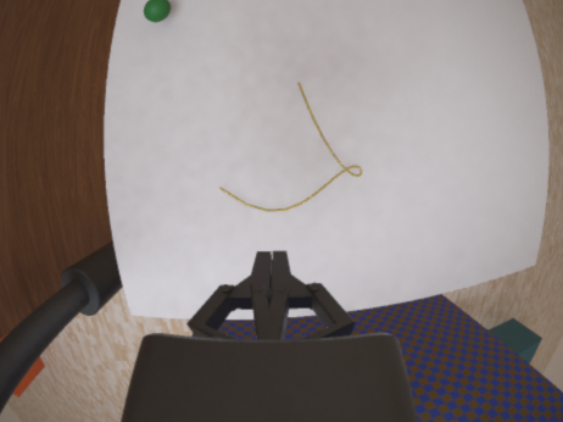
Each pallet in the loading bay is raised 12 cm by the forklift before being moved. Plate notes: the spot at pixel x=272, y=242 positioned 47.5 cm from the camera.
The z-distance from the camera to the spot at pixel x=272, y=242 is 47.5 cm.
